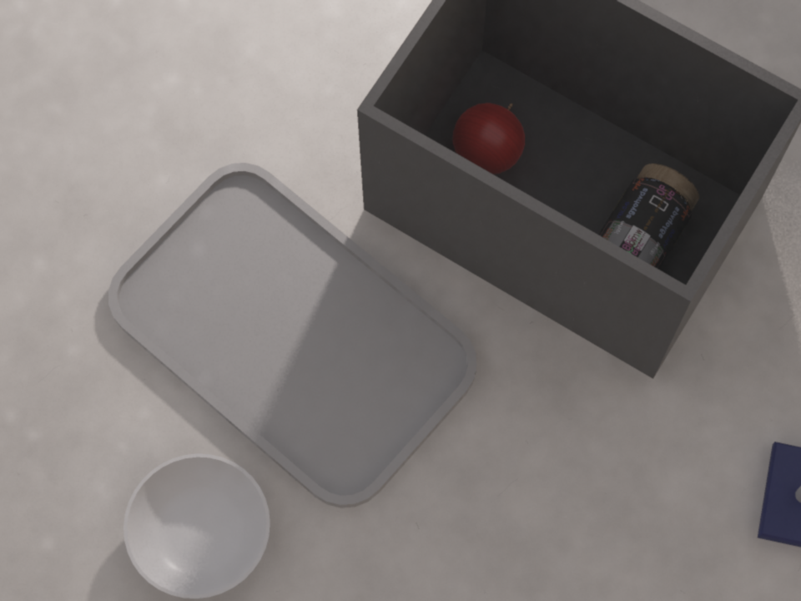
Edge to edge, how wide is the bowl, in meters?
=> 0.12 m
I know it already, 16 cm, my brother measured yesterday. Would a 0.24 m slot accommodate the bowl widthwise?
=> yes
